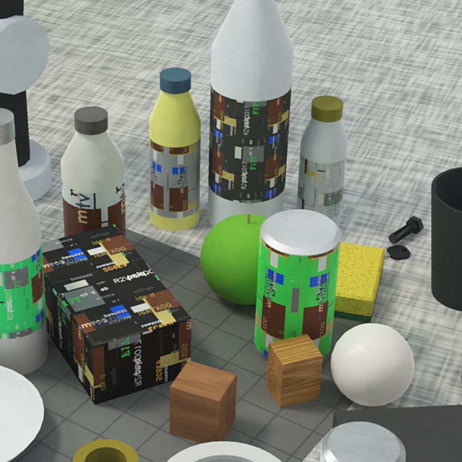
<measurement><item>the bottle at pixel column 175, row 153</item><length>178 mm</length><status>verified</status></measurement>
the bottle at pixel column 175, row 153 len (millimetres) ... 178
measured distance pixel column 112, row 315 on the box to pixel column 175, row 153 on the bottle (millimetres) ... 247
